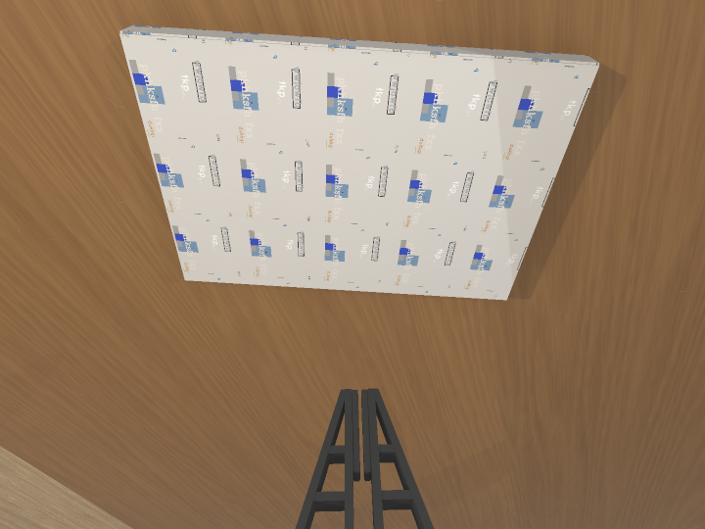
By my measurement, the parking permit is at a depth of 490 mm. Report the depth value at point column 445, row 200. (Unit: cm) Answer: 26.6 centimetres.
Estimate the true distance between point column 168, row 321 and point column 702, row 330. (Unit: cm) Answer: 46 centimetres.
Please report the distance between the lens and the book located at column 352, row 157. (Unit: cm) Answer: 25 centimetres.
